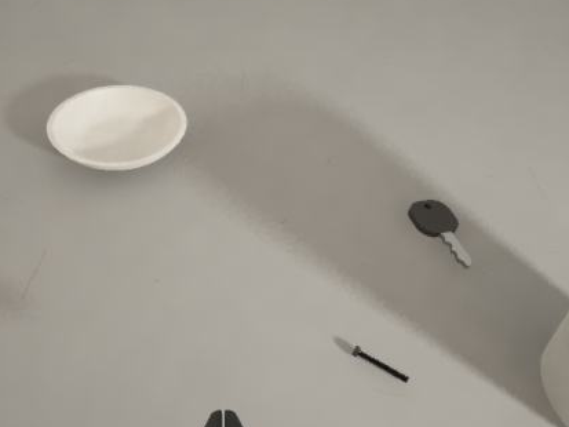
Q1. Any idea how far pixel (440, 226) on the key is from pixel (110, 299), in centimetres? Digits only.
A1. 17.4

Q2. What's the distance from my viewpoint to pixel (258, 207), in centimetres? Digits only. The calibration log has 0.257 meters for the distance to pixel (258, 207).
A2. 25.7

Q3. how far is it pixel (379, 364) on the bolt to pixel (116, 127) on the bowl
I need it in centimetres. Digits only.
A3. 20.2

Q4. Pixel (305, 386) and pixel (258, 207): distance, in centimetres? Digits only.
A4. 10.1

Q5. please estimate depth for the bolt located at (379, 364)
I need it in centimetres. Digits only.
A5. 20

